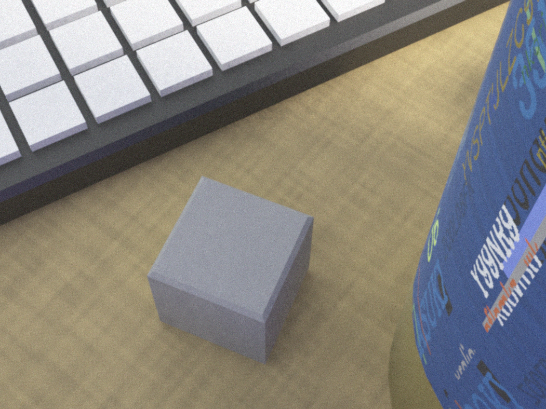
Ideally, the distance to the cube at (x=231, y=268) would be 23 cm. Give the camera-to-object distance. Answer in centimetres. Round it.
19 cm
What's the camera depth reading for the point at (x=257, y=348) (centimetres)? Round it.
20 cm
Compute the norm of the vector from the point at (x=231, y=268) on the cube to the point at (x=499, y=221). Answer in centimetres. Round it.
9 cm
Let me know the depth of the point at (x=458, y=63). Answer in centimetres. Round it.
26 cm
